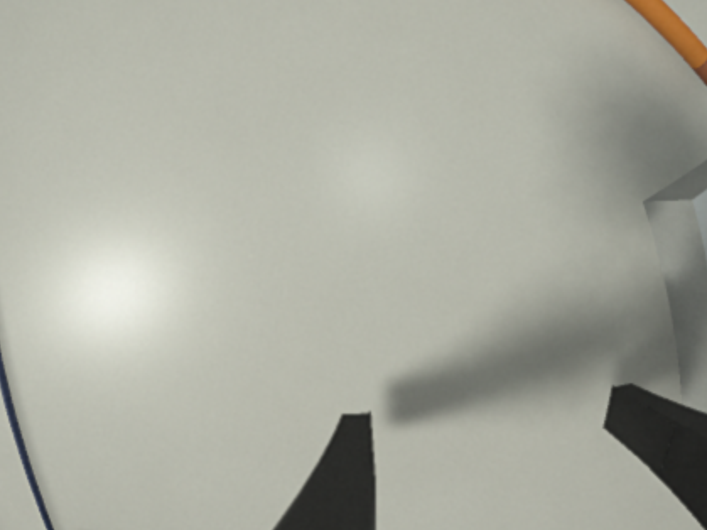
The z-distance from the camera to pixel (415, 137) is 8.9 cm.
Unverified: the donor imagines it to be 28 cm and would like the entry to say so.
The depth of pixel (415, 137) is 8.9 cm.
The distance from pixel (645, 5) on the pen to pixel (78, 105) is 18.3 cm.
